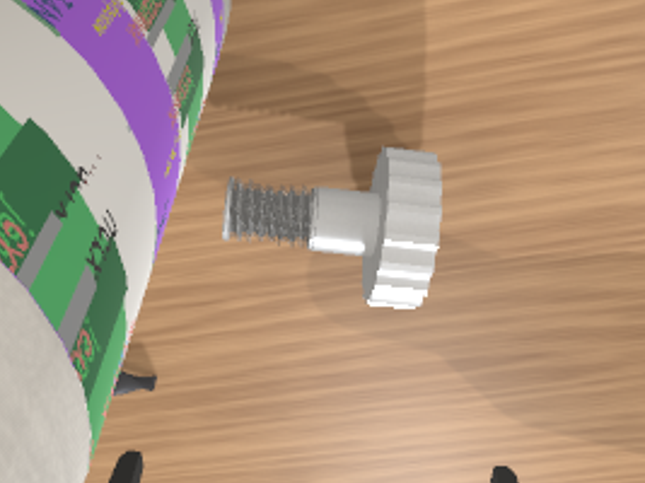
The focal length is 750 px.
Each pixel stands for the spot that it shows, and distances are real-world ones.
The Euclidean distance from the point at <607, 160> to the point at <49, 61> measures 15.3 cm.
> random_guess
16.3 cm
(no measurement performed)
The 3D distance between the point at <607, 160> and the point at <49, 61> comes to 15.3 cm.
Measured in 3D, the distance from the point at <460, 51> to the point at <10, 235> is 13.6 cm.
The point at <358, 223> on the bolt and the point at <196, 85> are 6.1 cm apart.
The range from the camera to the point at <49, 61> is 7.9 cm.
